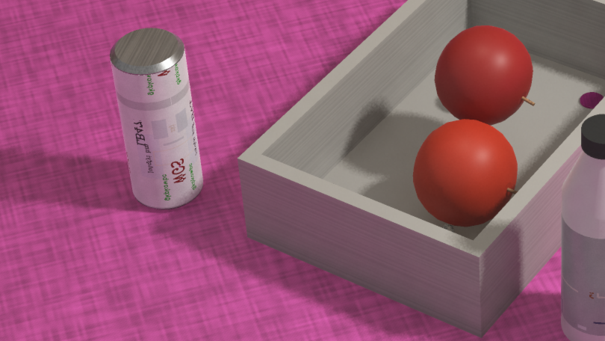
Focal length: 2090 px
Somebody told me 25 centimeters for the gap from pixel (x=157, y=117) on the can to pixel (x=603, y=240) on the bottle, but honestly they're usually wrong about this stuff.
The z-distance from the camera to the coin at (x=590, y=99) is 160 centimeters.
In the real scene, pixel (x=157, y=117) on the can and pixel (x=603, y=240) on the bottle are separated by 34 centimeters, point to point.
